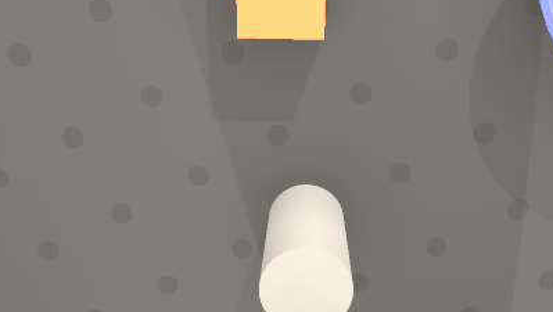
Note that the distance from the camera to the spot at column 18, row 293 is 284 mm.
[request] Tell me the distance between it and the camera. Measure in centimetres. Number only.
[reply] 28.4
